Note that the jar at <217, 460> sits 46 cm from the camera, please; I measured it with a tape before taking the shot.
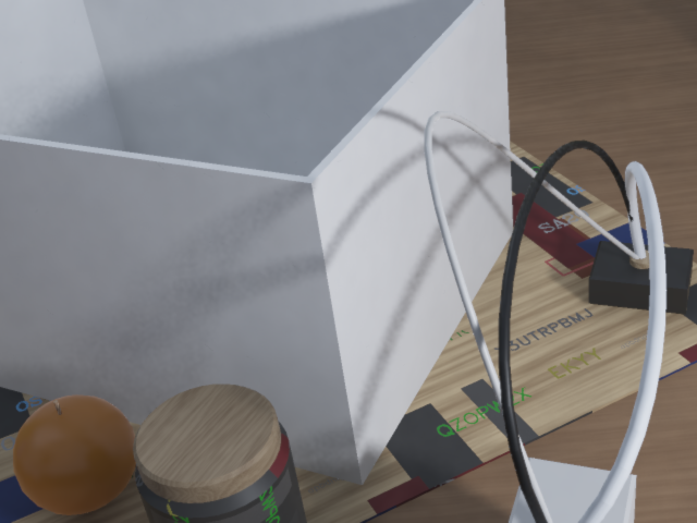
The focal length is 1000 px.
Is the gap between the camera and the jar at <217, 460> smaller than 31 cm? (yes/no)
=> No.
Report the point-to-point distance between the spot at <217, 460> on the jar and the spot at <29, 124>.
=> I get 43 cm.
